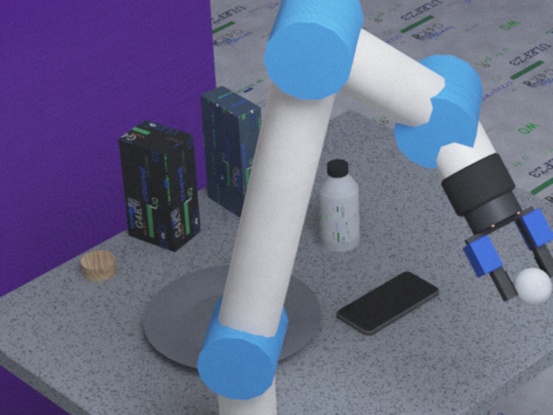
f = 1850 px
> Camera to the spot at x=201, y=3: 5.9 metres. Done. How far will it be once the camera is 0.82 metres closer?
5.08 metres
